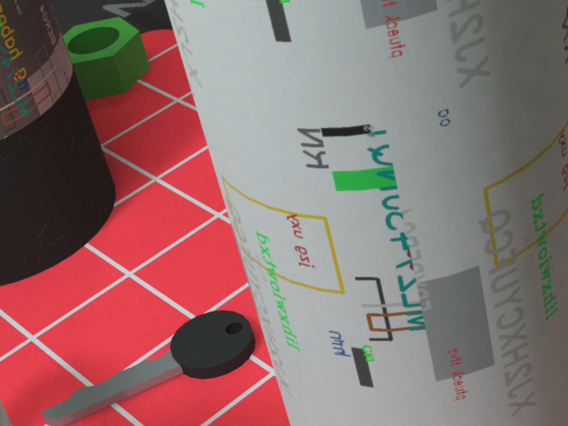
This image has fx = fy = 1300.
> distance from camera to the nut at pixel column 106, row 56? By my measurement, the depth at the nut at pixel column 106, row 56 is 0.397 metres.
0.397 metres
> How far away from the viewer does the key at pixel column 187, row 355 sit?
0.294 metres
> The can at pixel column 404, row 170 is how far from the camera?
0.16 metres
